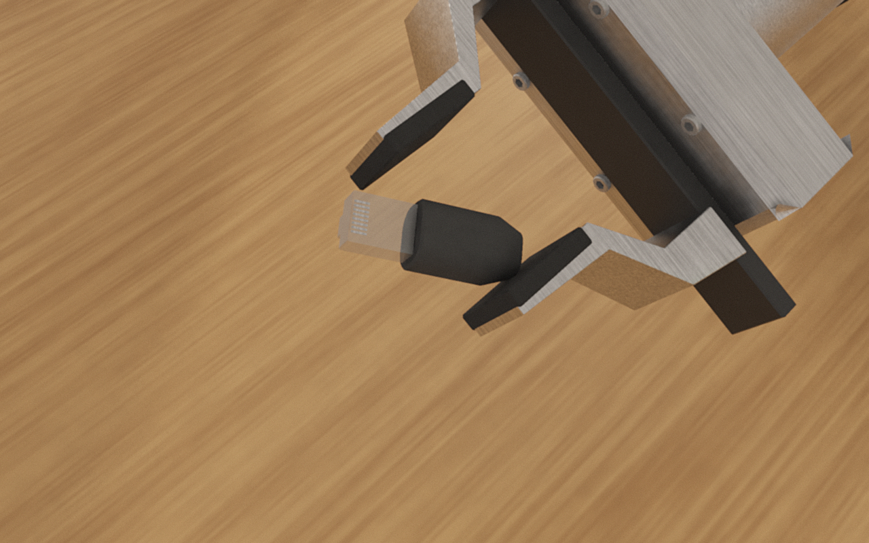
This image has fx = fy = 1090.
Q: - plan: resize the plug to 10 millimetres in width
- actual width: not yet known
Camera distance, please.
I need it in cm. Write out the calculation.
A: True size ≈ 1.6 cm
Edges: (423, 273), (438, 202)
Apparent size = √((438 − 423)² + (273 − 202)²) = 73 px
Depth = focal length × true size ÷ apparent size = 1090 × 1.6 ÷ 73 = 23.9 cm
